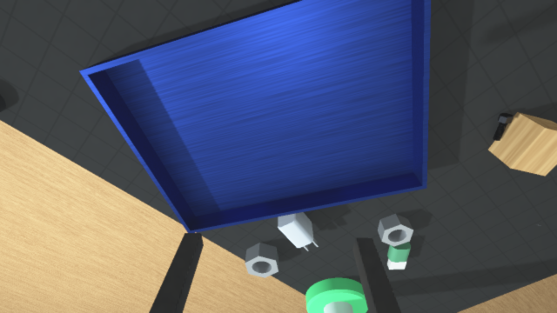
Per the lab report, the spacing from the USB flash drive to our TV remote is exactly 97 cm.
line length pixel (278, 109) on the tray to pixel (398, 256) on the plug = 23.5 cm
